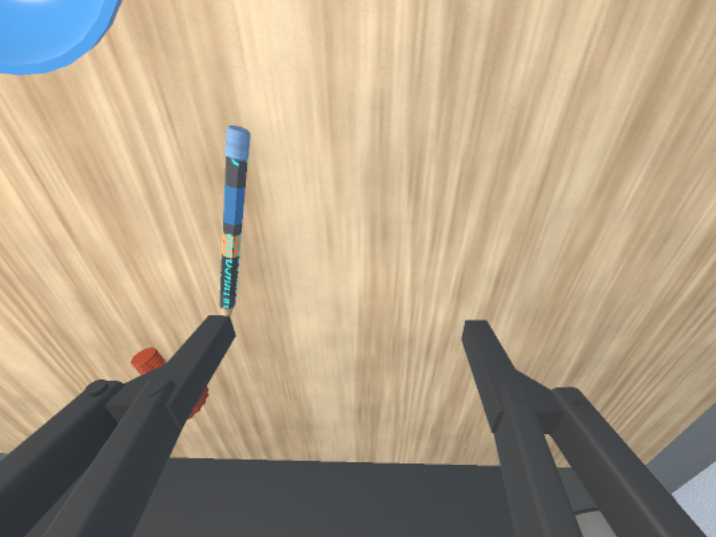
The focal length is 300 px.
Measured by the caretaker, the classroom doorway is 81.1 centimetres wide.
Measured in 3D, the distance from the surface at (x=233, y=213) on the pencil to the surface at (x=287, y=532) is 53.7 centimetres.
